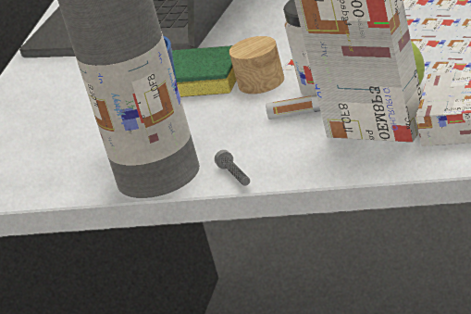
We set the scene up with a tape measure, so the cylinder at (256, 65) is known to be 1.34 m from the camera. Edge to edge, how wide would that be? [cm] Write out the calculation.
Distance ≈ 134.0 cm (from the question)
Edges: (234, 70), (279, 59)
Span in pixels = sqrt((279 - 234)^2 + (70 - 59)^2) = 46 px
Focal length ≈ 1580 px
Actual span = distance * span in pixels / focal length = 134.0 * 46 / 1580 = 3.9 cm
